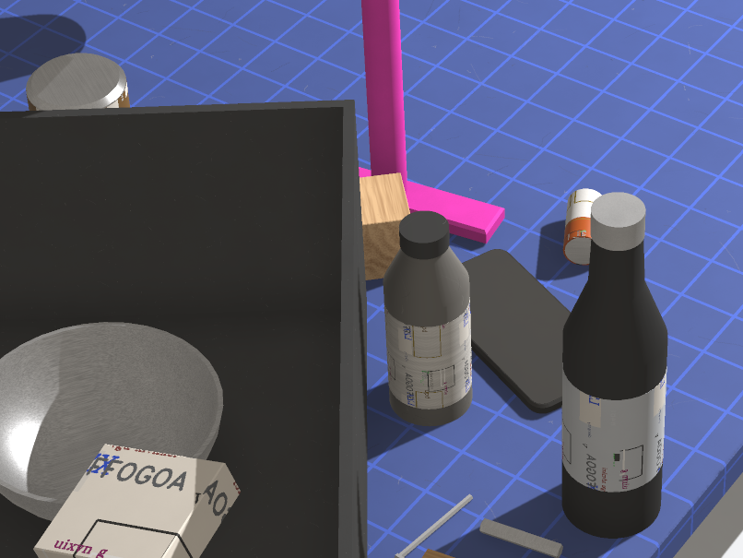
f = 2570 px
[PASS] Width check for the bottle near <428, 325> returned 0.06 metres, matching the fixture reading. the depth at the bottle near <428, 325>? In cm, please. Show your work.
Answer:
Real size ~ 6.0 cm (your figure)
Endpoints: (385, 320), (469, 316)
Size in the image = sqrt((469 - 385)**2 + (320 - 316)**2) = 84 px
Distance = focal length * real size / size in the image = 2570 * 6.0 / 84 = 183.6 cm
